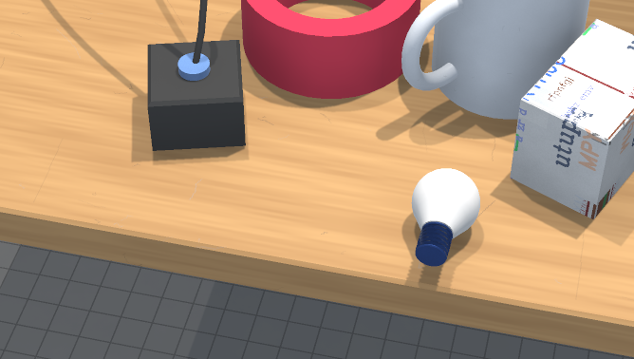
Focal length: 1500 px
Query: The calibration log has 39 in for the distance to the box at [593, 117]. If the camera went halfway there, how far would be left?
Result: 19.5 in.
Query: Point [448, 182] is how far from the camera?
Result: 39.1 in.
